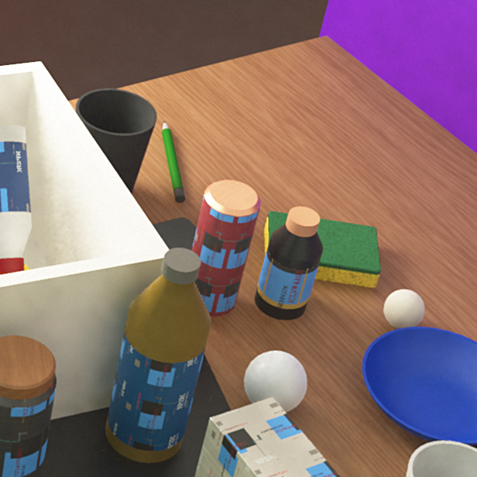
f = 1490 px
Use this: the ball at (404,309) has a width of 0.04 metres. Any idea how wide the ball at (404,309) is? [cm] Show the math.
Physical size ≈ 4.0 cm (as stated)
No estimate is needed, so the answer is 4.0 cm.
